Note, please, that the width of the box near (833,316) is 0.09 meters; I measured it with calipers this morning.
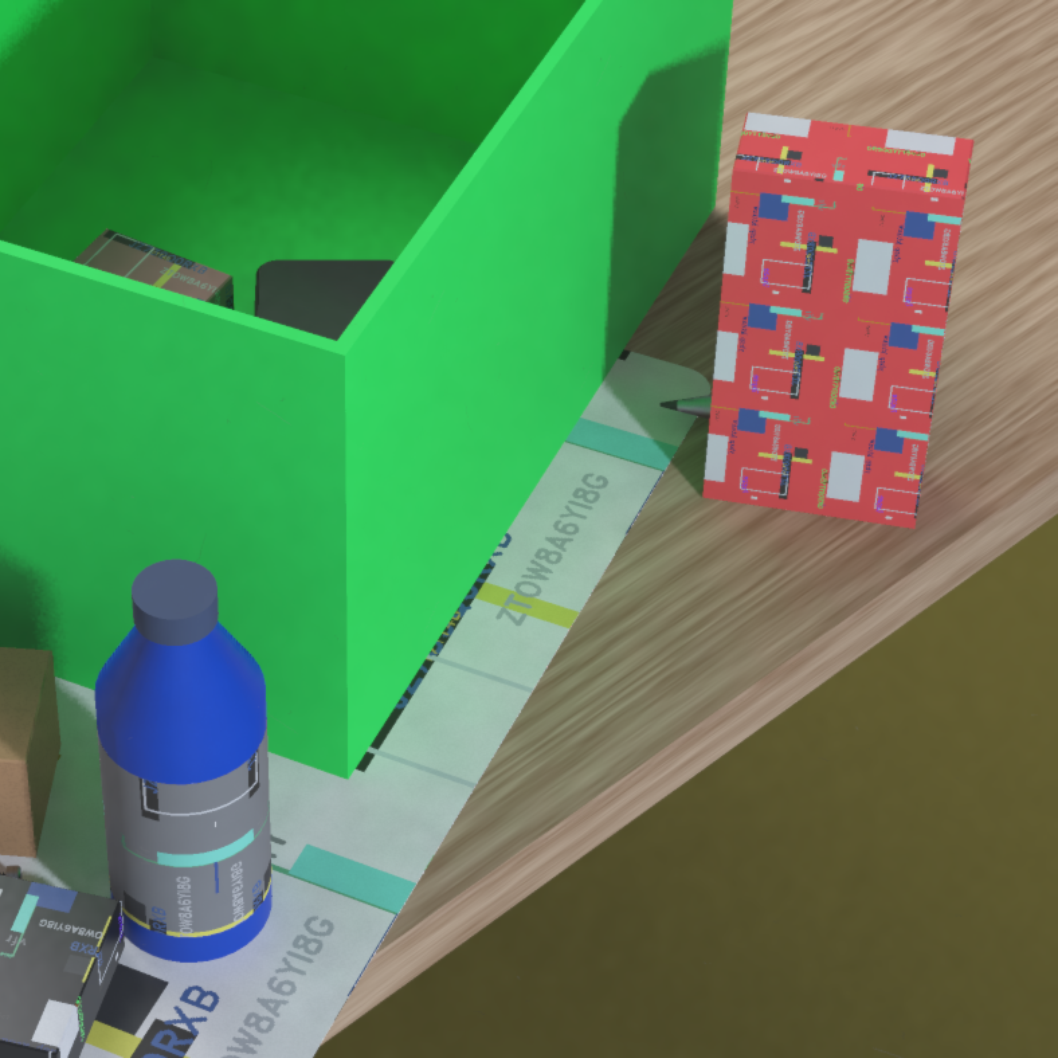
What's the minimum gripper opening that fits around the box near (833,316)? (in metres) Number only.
0.09
